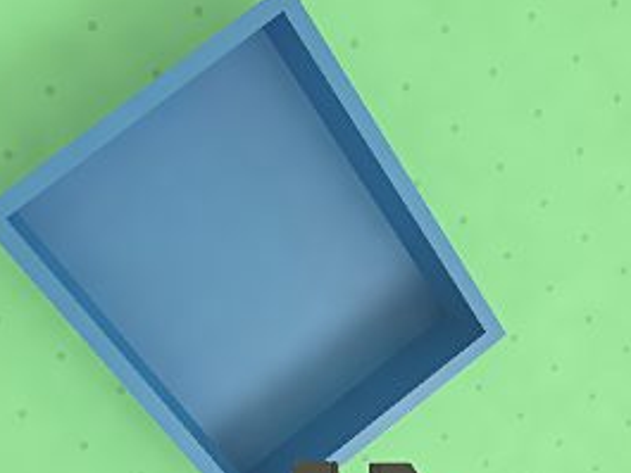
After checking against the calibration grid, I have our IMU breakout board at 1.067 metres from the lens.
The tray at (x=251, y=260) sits 0.327 metres from the camera.
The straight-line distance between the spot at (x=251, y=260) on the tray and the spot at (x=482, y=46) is 0.143 metres.
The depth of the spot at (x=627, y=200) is 0.384 metres.
